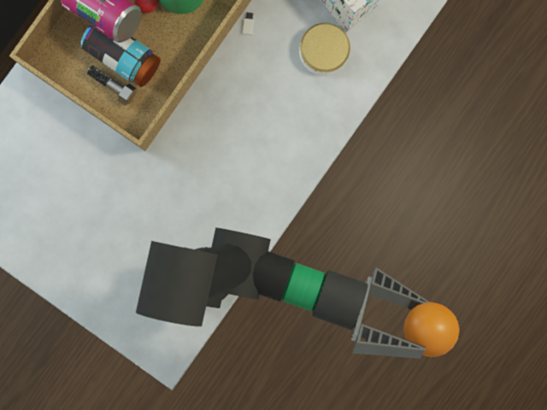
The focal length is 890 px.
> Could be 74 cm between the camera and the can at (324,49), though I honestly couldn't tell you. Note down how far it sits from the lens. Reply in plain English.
Depth: 149.6 cm.
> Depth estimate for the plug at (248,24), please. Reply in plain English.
Roughly 152.4 cm from the viewpoint.
